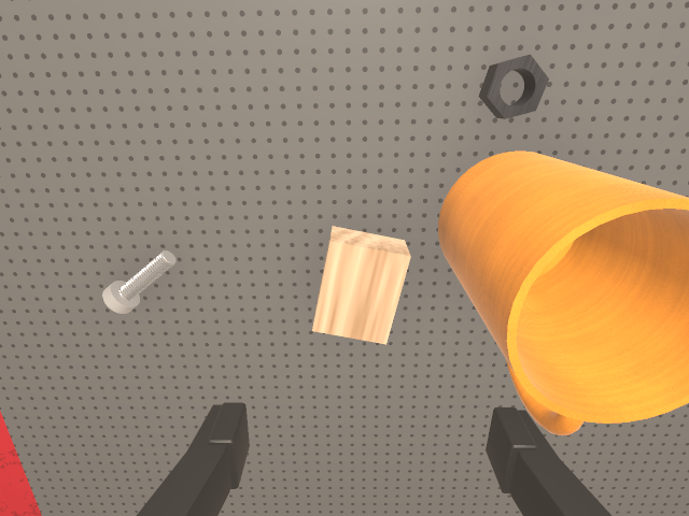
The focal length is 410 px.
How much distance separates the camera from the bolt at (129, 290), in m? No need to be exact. 0.24 m
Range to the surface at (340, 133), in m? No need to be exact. 0.22 m
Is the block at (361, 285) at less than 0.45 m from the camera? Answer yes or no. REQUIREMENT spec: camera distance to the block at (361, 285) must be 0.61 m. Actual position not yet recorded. yes
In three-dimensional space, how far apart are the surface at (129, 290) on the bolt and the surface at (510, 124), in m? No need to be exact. 0.23 m
